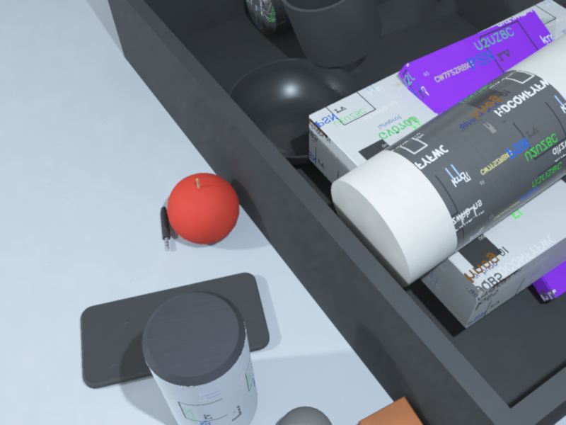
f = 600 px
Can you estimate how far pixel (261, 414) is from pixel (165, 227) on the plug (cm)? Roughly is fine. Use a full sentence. From pixel (165, 227) on the plug to pixel (261, 414) it is 20 centimeters.
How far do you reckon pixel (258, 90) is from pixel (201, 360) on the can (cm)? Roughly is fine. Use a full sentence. As the crow flies, pixel (201, 360) on the can to pixel (258, 90) is 37 centimeters.
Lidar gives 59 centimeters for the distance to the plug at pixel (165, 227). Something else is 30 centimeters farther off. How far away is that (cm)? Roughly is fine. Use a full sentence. That comes to 89 centimeters.
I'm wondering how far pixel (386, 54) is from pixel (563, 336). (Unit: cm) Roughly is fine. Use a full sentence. From pixel (563, 336) to pixel (386, 54) it is 40 centimeters.
